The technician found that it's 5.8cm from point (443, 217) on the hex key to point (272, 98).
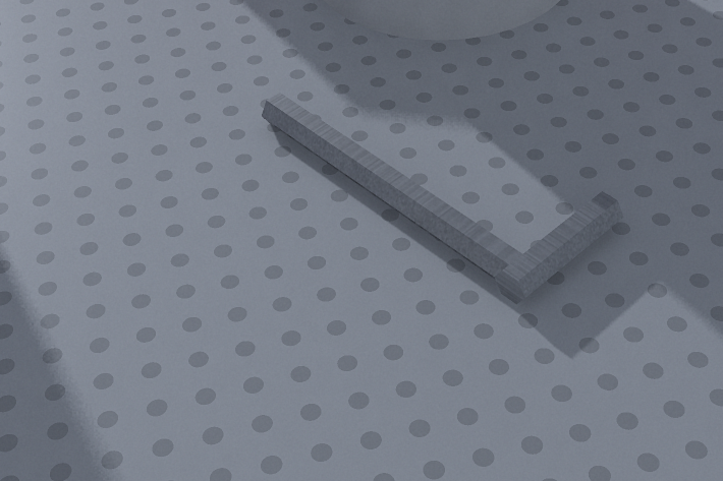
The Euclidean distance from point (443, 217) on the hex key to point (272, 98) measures 5.8cm.
